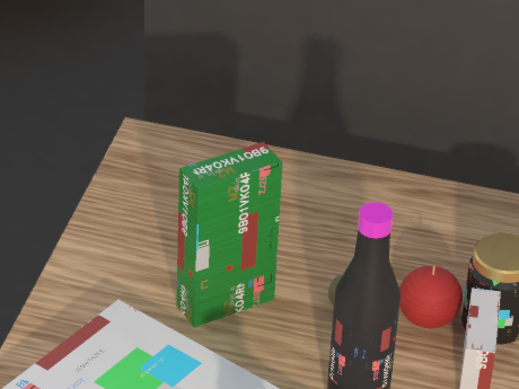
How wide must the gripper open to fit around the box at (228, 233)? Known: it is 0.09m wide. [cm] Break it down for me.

Real span = 9.0 cm (from the question)
No estimate is needed, so the answer is 9.0 cm.
